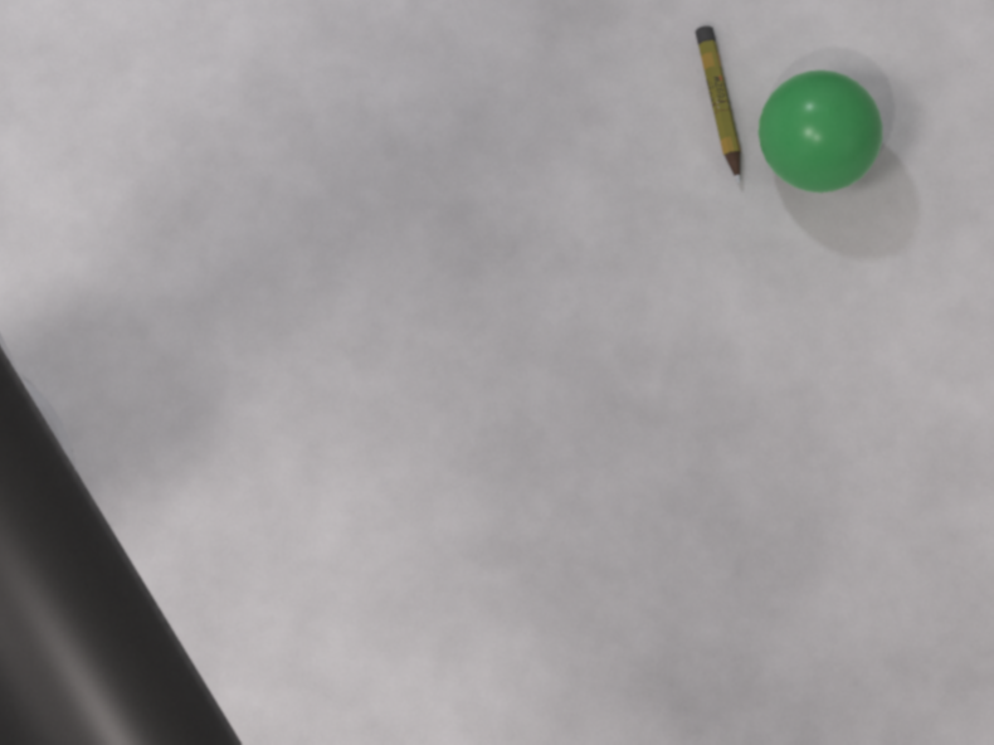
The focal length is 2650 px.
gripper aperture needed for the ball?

7 centimetres.

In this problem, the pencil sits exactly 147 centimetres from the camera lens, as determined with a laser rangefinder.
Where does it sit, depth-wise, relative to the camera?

147 centimetres.

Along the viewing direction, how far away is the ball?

141 centimetres.

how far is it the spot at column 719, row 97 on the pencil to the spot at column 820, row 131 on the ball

8 centimetres.

